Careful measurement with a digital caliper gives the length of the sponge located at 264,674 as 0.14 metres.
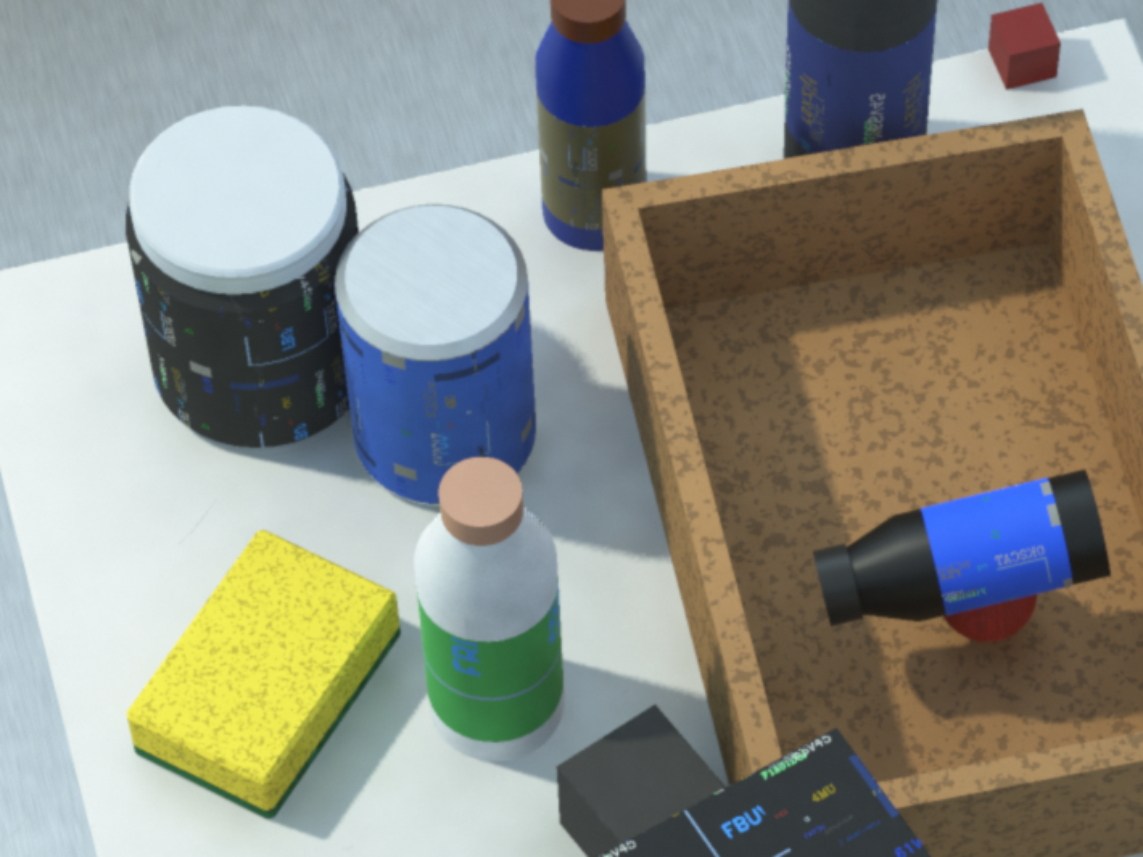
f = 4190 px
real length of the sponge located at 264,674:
0.14 metres
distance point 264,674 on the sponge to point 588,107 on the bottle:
0.36 metres
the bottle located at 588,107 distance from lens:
2.29 metres
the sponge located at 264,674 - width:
0.09 metres
